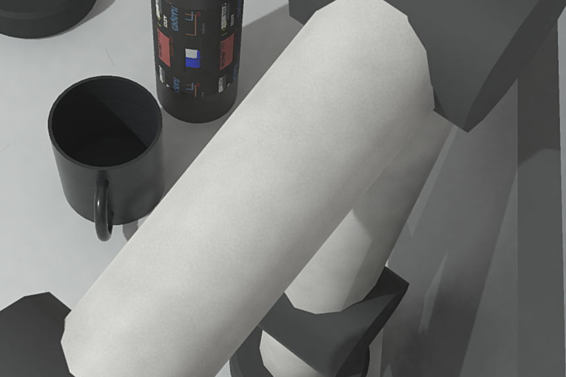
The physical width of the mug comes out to 88 millimetres.
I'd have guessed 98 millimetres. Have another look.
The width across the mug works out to 88 millimetres.
